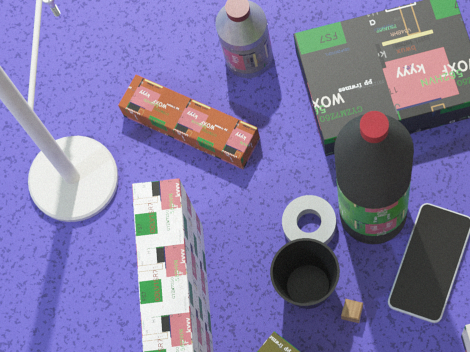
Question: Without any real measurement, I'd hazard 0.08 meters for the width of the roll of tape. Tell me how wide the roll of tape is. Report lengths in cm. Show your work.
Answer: Distance from the camera ≈ 147.3 cm
Opposite edges: (282, 216), (335, 221)
Size in the image = √((335 − 282)² + (221 − 216)²) = 53 px
Focal length ≈ 1150 px
True size = distance from the camera × size in the image / focal length = 147.3 × 53 / 1150 = 6.8 cm
